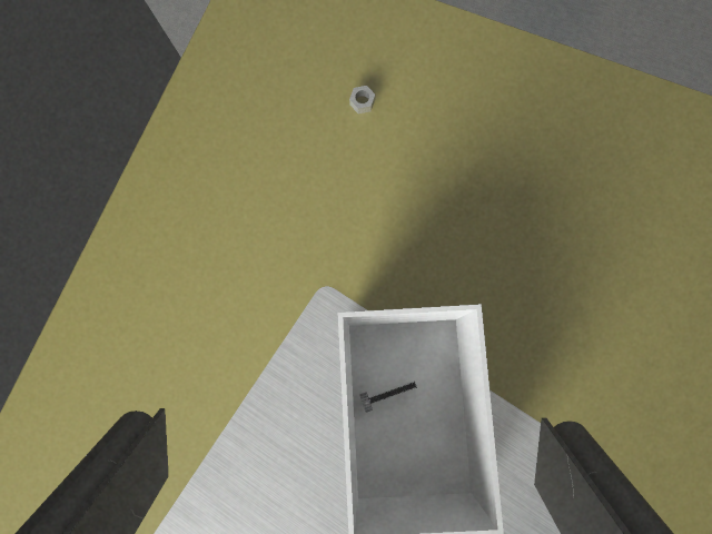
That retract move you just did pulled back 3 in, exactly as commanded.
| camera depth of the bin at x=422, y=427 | 16 in |
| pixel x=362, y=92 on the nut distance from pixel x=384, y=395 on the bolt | 10 in |
